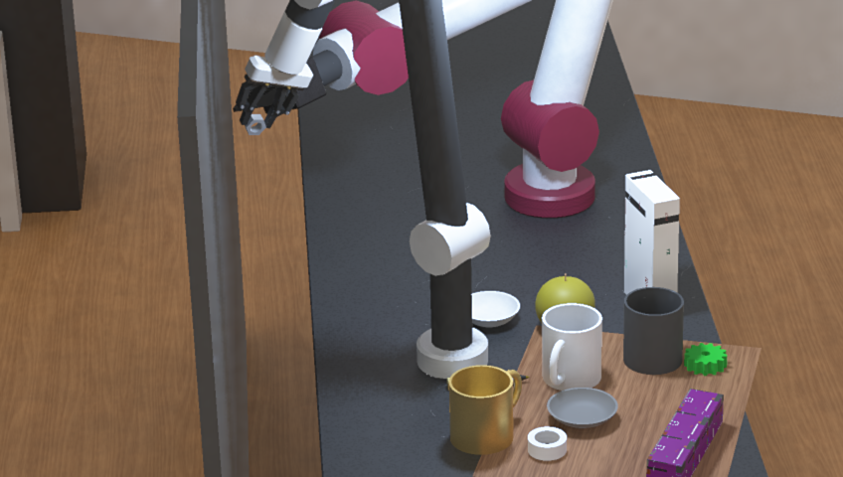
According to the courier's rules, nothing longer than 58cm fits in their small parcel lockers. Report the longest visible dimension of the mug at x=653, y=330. 12cm
